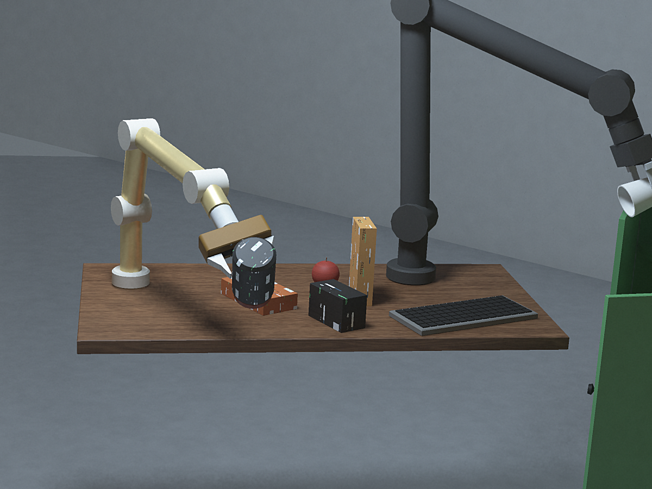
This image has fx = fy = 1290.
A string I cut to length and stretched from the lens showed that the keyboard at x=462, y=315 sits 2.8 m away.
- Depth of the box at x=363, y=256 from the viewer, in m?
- The depth is 2.8 m.
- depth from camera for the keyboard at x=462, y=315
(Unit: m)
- It's 2.8 m away.
